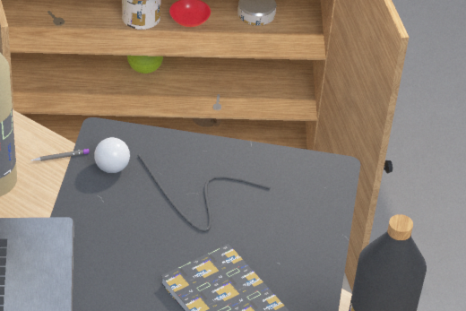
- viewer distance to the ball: 7.4 ft
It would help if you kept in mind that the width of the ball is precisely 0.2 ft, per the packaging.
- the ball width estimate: 0.2 ft
